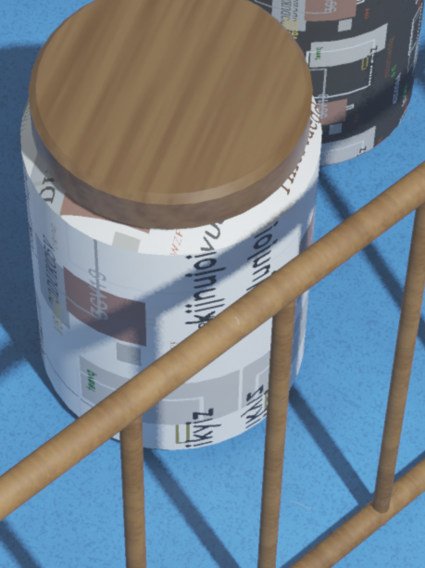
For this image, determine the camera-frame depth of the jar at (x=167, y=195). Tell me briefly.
I'd estimate 0.577 metres.

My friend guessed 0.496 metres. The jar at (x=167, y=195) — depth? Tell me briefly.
The depth is 0.577 metres.

